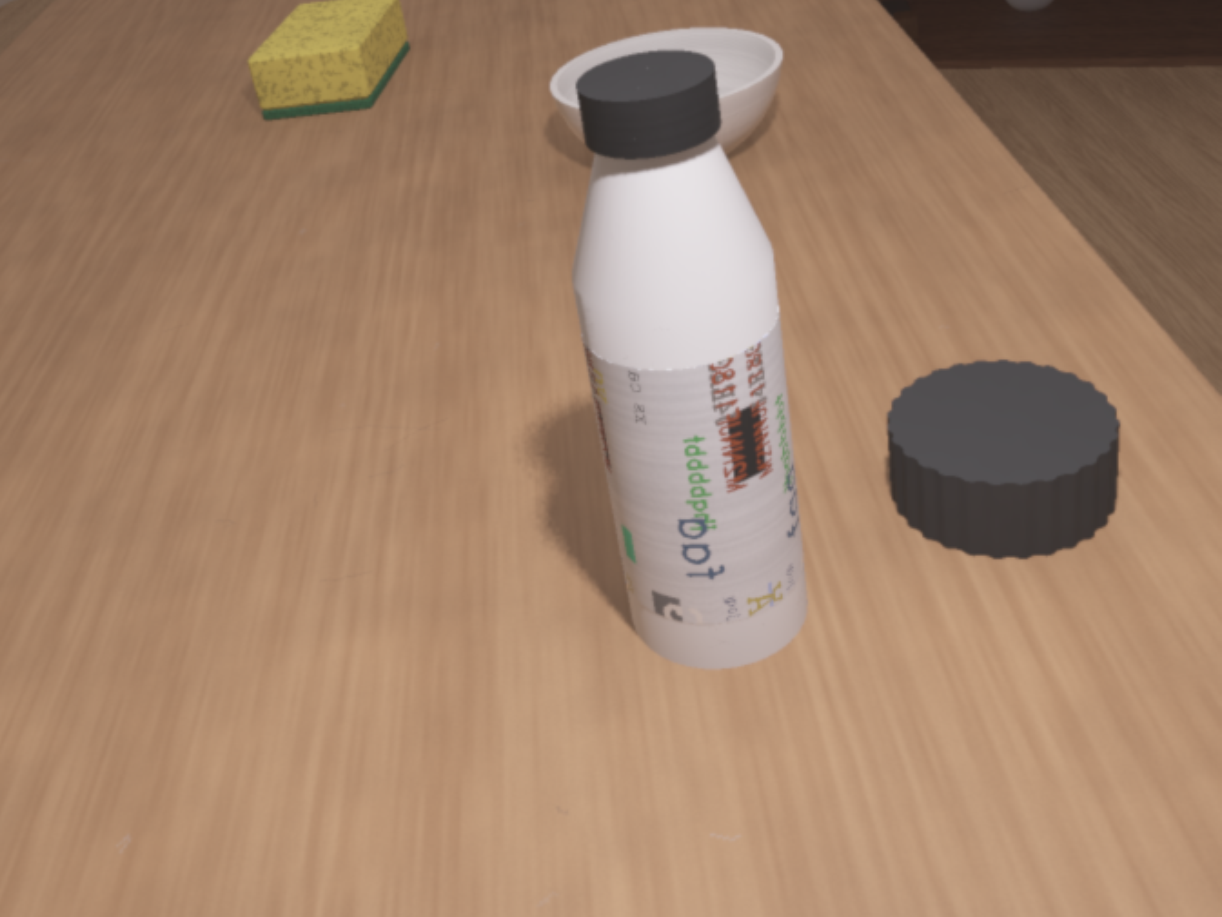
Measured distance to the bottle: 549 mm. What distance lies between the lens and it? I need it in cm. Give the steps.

Depth = 54.9 cm (as stated)
So the depth is 54.9 cm.
